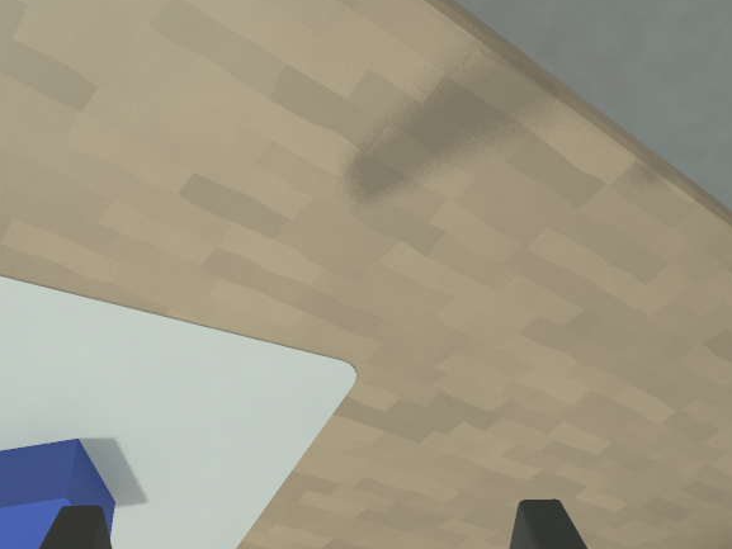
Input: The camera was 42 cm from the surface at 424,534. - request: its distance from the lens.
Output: That's 42 cm.
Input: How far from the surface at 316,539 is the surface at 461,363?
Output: Straight line: 16.6 cm.
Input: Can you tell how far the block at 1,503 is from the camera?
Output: 28.3 cm.
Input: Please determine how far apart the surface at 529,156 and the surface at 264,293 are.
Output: I get 11.7 cm.
